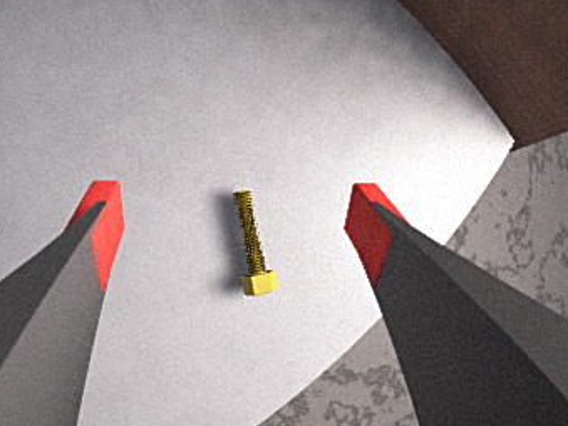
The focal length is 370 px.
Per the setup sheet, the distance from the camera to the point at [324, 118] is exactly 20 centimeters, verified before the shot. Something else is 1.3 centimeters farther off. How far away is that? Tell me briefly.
Going by the figure you gave, it's 21.3 centimeters.

